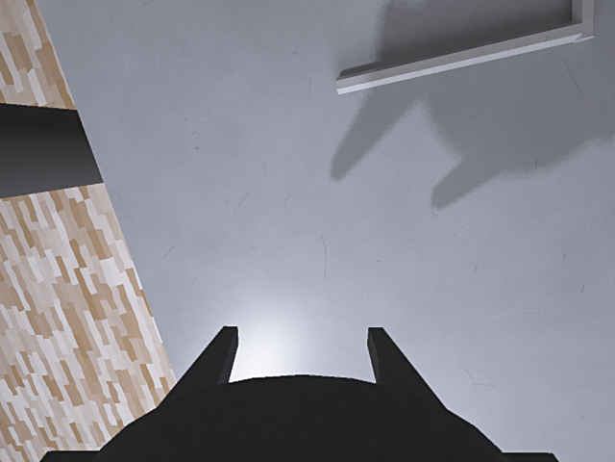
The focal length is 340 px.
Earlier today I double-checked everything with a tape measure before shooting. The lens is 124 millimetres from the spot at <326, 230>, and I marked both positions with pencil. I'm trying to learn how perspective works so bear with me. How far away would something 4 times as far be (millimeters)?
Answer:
496 mm
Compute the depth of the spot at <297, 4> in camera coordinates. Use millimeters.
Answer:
107 mm
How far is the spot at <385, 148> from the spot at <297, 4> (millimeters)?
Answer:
53 mm
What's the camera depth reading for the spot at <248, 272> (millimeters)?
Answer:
136 mm
